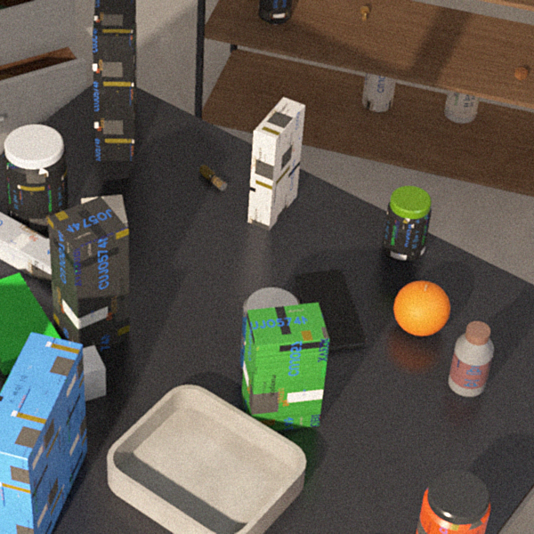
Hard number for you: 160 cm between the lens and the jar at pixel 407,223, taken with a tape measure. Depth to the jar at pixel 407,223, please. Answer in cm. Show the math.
Depth ≈ 160.0 cm (your figure)
No estimate is needed, so the answer is 160.0 cm.
